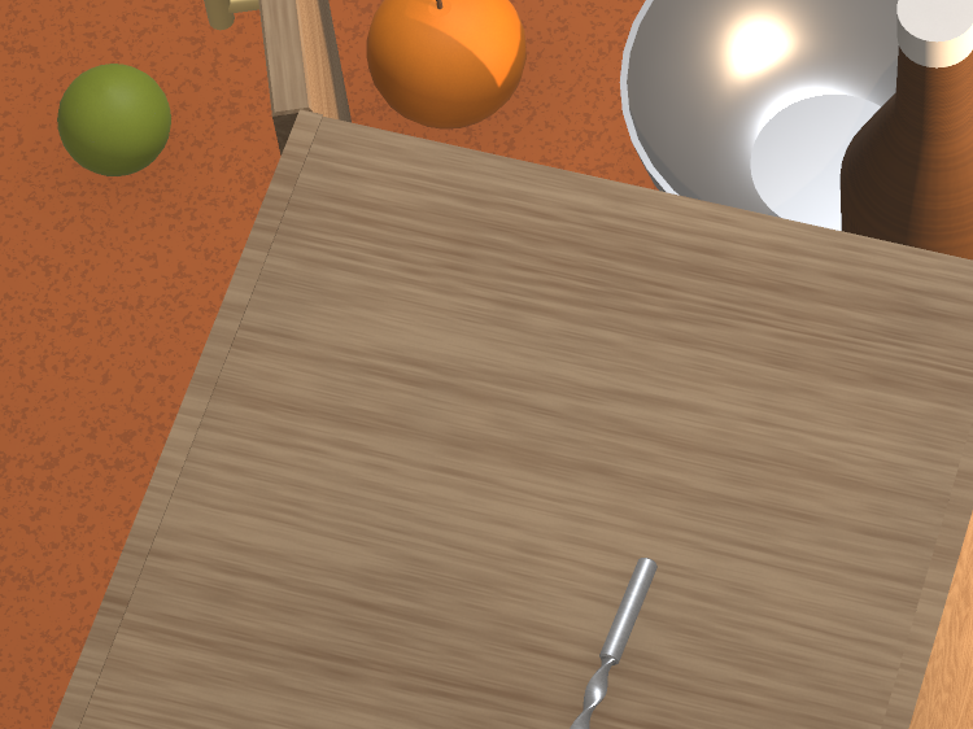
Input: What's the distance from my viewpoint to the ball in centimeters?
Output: Approx. 199 cm
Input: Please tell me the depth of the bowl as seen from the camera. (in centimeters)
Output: Approx. 204 cm
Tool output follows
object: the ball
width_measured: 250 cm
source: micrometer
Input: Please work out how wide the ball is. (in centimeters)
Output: About 5 cm, going by the photo. Is 250 cm a typo?
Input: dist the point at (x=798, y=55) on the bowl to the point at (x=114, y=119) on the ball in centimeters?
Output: Approx. 30 cm
